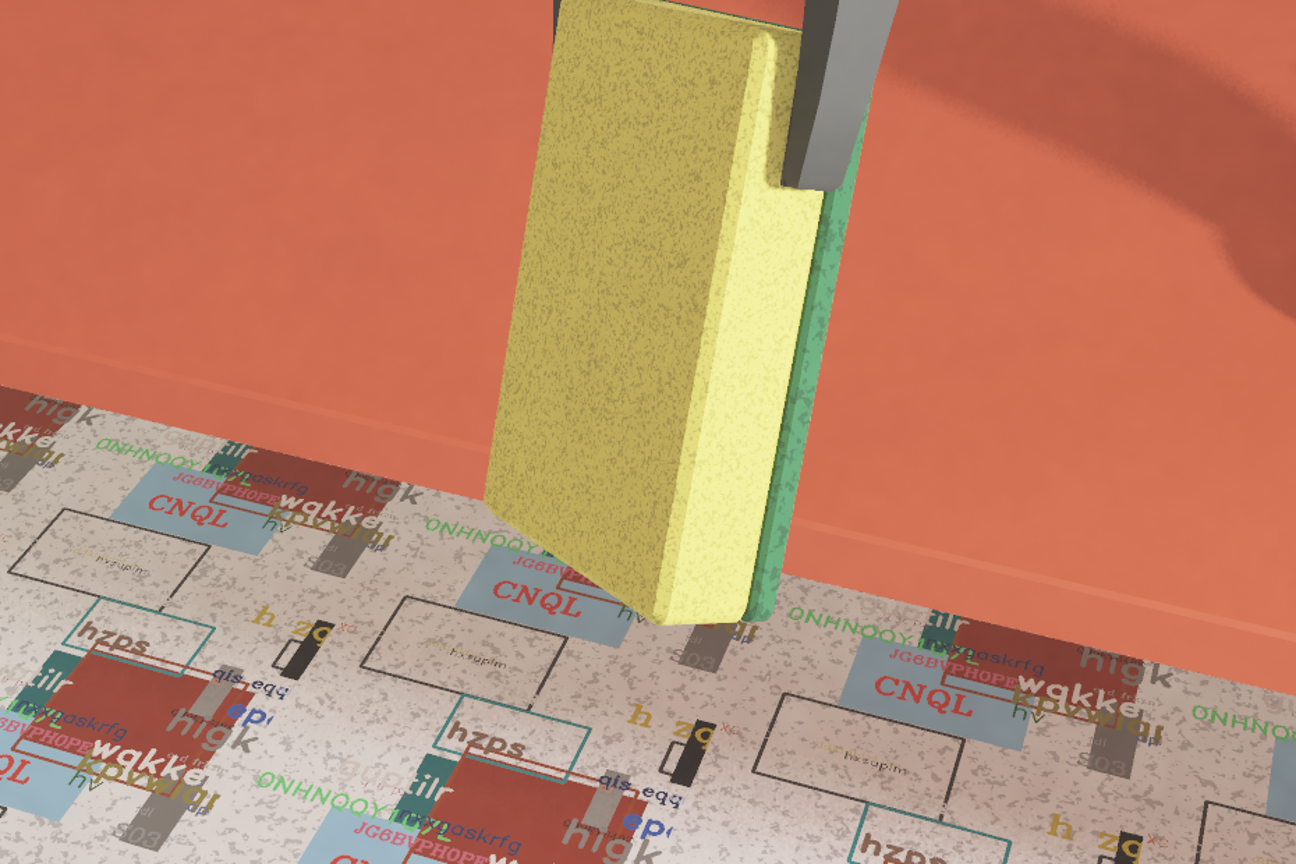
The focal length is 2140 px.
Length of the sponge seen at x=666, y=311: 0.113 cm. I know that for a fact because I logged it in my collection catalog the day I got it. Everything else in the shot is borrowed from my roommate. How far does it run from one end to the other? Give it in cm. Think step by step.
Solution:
0.113 cm can't be right, so I'll go by the picture.
Depth ≈ 40.2 cm
Endpoints: (613, 593), (723, 13)
Span in the image = √((723 - 613)² + (593 - 13)²) = 590 px
Real span = depth × span in the image / focal length = 40.2 × 590 / 2140 = 11.1 cm
